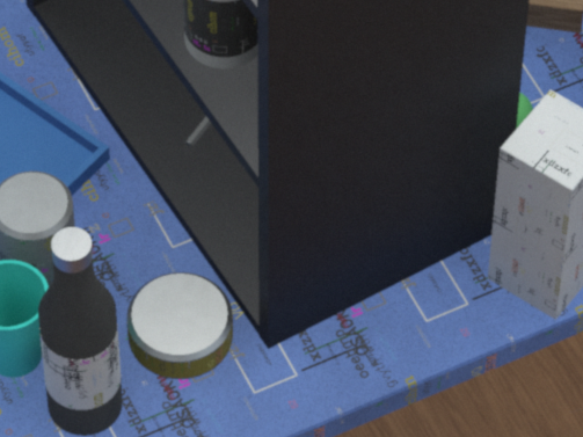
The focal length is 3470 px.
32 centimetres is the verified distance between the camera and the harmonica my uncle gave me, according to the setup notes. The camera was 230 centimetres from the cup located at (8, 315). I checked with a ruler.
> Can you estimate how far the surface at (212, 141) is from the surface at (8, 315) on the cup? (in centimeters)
20 centimetres.
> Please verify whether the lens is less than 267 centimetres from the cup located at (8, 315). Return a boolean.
True
